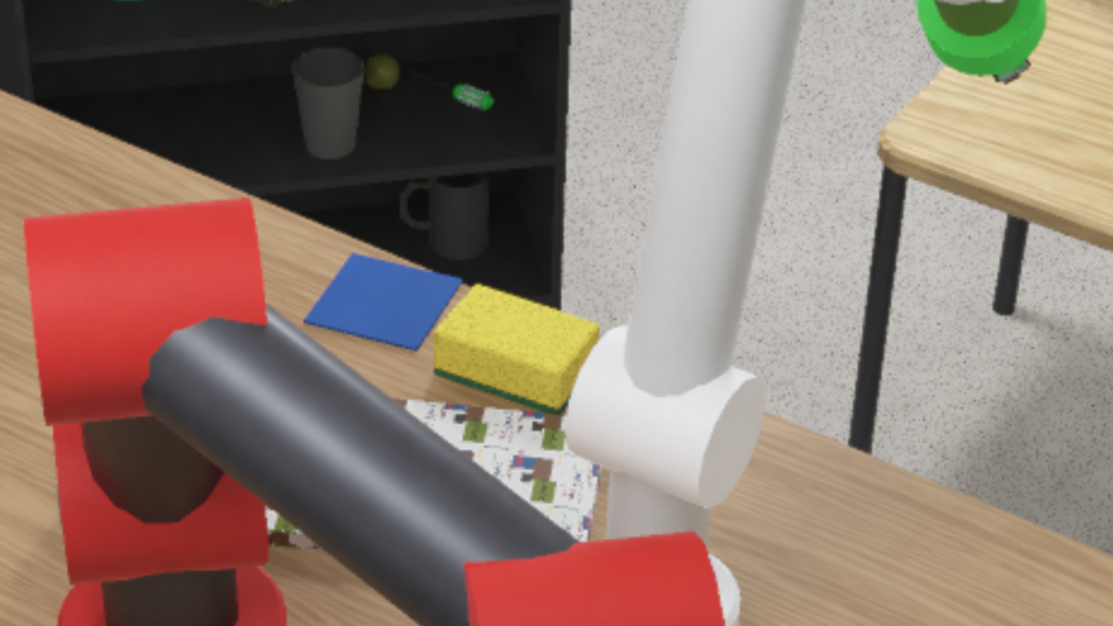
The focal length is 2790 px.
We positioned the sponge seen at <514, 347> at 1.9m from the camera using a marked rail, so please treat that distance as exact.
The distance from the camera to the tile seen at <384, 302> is 2m.
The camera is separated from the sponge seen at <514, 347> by 1.9m.
